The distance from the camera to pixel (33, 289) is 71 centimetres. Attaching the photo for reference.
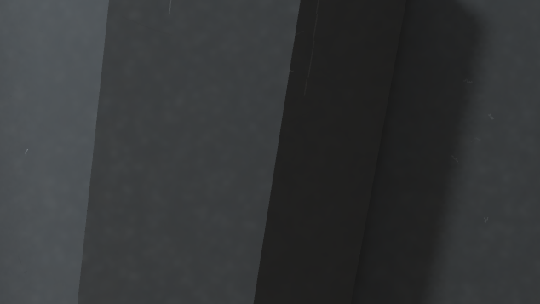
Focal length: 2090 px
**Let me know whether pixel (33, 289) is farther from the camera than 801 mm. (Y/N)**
N

